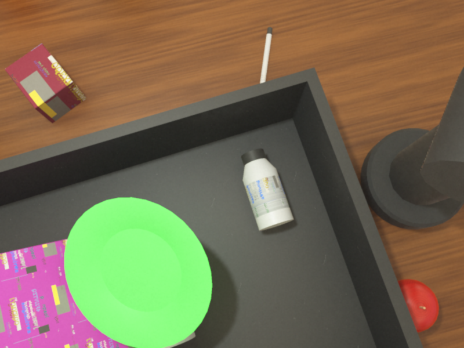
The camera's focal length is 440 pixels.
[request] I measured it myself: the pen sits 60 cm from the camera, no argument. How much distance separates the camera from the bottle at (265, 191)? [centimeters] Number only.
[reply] 51.8
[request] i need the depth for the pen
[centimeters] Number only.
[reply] 60
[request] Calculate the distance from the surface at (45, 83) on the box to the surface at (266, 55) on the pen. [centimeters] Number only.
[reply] 28.8
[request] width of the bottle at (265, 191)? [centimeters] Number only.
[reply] 4.3
